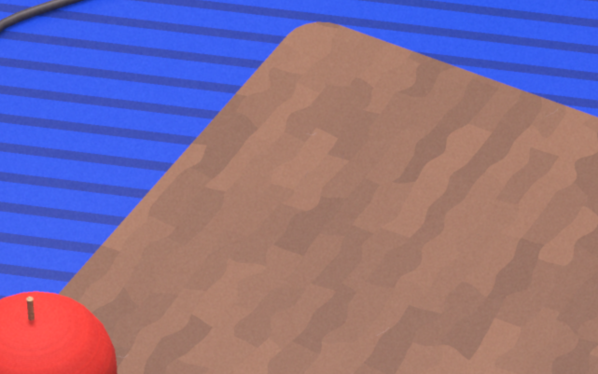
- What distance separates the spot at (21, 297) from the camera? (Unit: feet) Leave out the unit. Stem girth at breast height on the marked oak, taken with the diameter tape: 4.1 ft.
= 4.3
